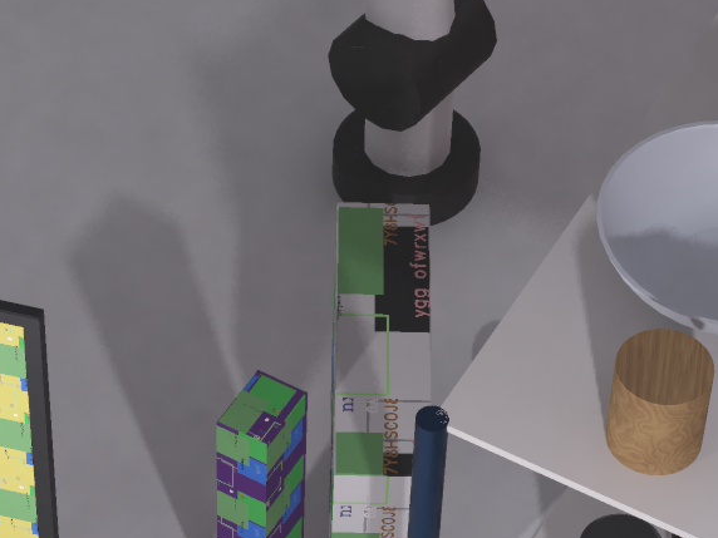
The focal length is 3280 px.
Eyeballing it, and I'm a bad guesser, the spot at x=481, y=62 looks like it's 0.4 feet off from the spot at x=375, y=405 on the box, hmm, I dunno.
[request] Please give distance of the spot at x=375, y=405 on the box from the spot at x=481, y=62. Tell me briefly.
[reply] About 1.2 feet, straight-line.
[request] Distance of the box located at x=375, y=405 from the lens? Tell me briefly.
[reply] Somewhere near 6.7 feet.
